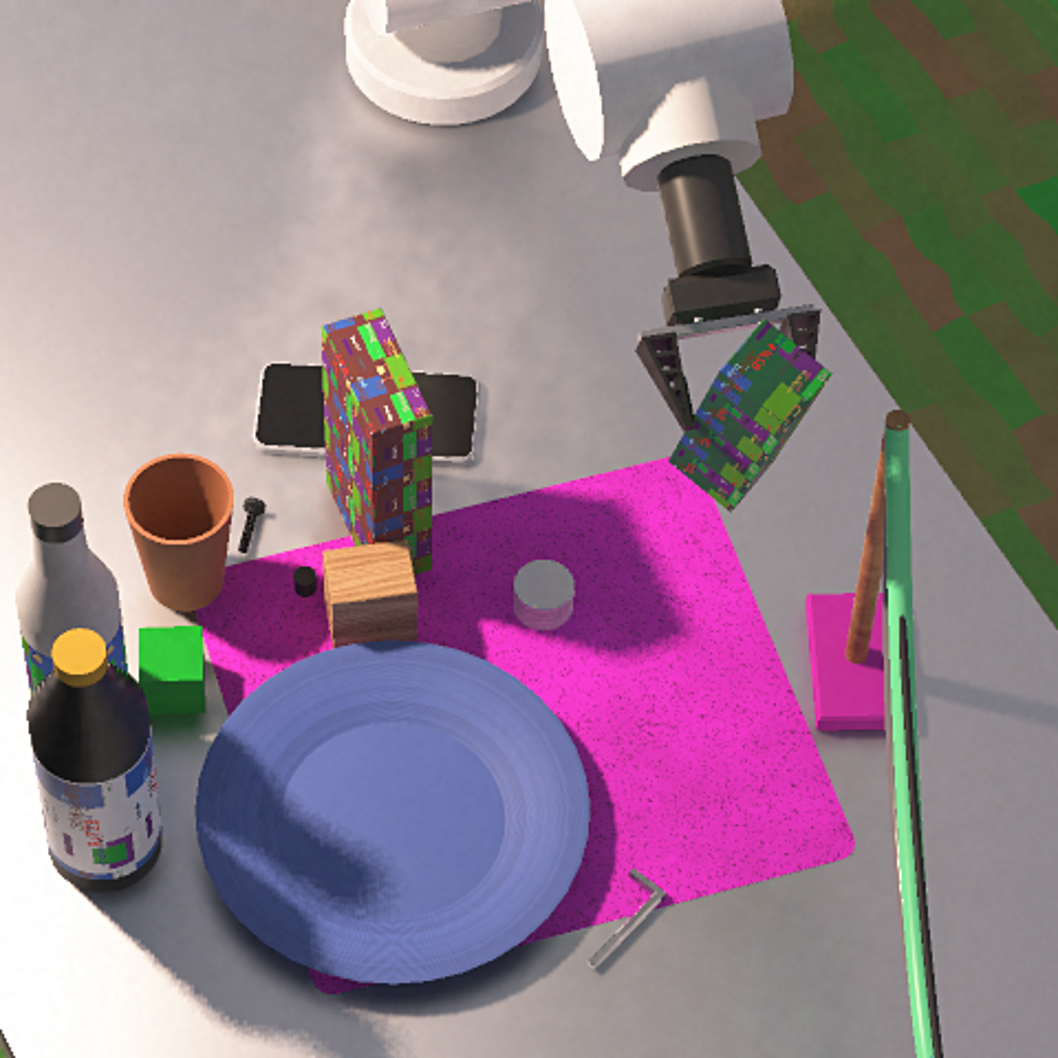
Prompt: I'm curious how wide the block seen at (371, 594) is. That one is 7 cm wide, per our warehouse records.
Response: 7 cm.

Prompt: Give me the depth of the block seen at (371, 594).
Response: 297 cm.

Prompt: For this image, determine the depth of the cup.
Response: 305 cm.

